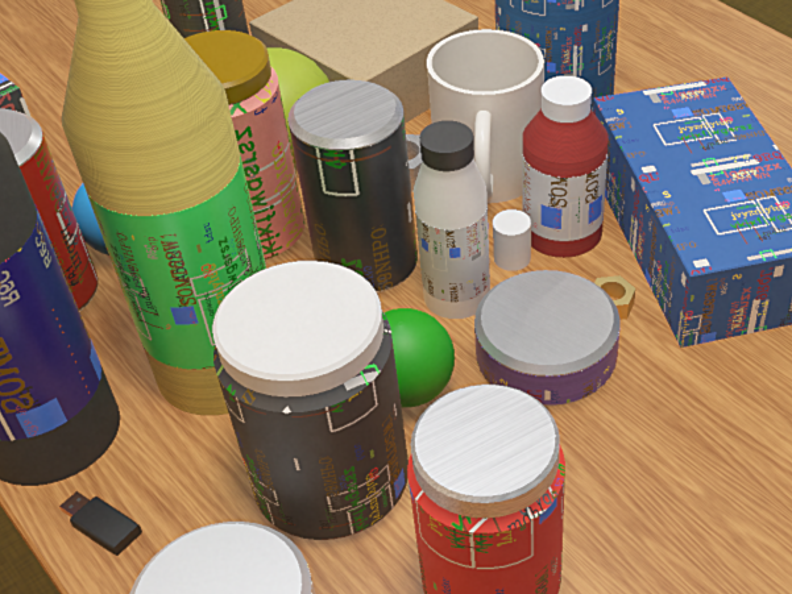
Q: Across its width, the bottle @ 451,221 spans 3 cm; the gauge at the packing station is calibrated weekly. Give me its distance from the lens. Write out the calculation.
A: Physical size = 3.0 cm (as stated)
Edges: (417, 222), (487, 216)
Size in the image = √((487 − 417)² + (222 − 216)²) = 70 px
Focal length ≈ 1120 px
Distance from the camera = focal length × physical size / size in the image = 1120 × 3.0 / 70 = 48.0 cm
